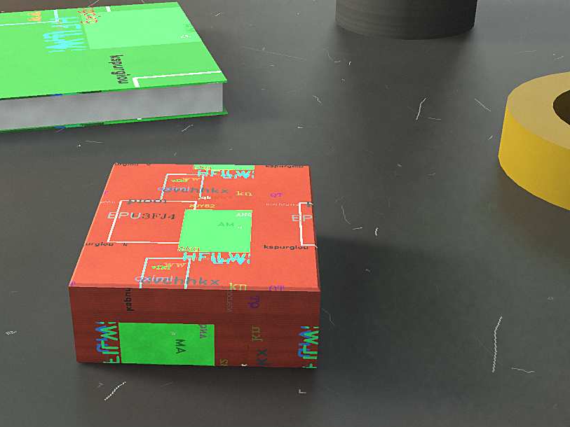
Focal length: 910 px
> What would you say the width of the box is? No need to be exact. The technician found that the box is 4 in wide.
4 in
